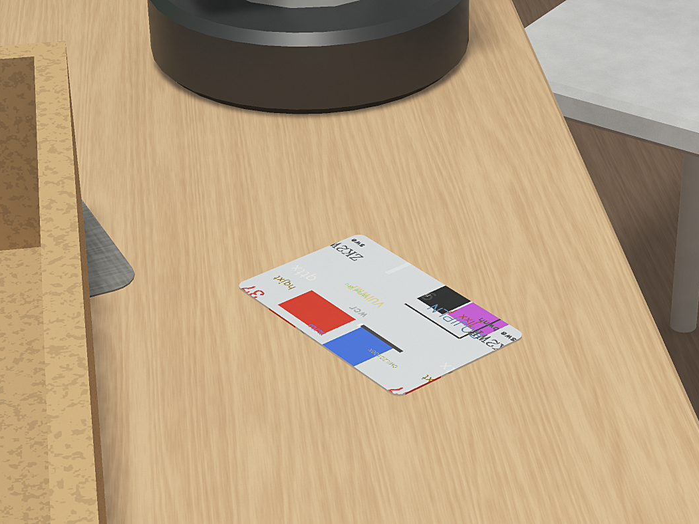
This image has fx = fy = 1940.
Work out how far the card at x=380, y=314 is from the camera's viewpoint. 63.8 cm
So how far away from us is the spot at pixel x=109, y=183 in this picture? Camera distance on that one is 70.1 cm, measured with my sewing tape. 70.1 cm
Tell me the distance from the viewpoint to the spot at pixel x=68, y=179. 54.9 cm
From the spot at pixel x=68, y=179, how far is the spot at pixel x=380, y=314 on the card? 12.1 cm
